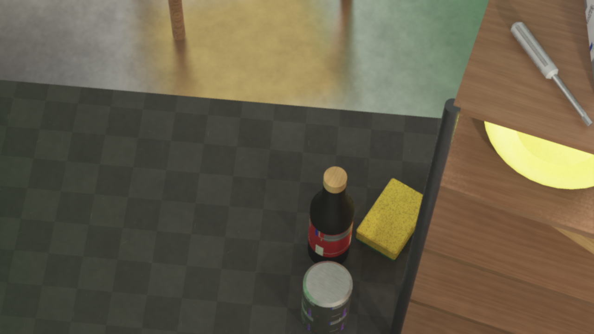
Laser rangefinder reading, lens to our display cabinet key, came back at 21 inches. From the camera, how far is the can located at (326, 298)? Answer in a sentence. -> The z-distance from the camera to the can located at (326, 298) is 65 inches.
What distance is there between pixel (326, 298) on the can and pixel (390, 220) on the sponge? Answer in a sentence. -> The direct distance between pixel (326, 298) on the can and pixel (390, 220) on the sponge works out to 8.1 inches.
